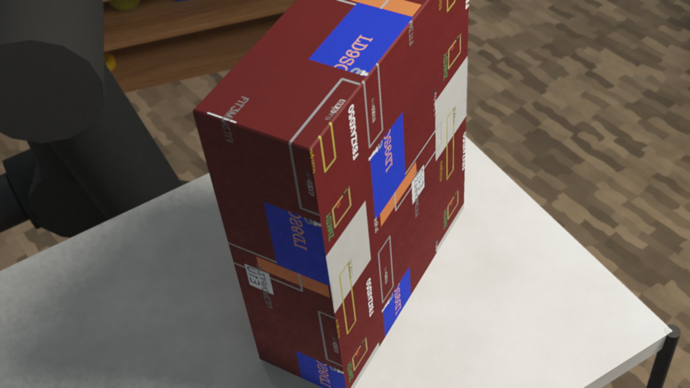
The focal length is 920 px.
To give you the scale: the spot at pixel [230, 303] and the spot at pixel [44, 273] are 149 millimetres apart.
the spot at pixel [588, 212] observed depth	2188 millimetres.
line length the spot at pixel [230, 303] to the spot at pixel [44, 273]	149 millimetres.
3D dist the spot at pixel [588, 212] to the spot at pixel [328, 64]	1816 millimetres.
